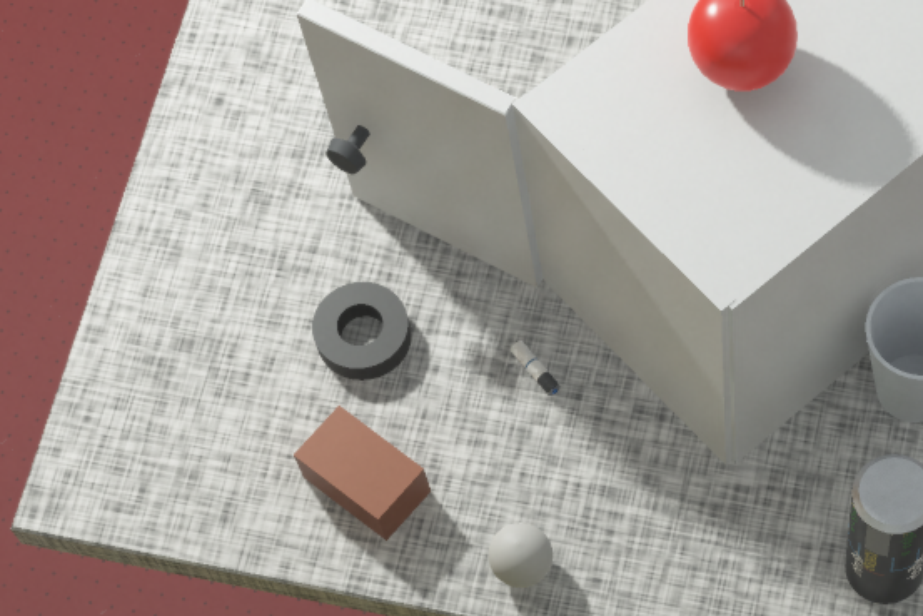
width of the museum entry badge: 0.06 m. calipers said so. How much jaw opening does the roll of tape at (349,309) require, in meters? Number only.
0.06

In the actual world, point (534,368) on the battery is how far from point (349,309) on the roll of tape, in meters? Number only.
0.14

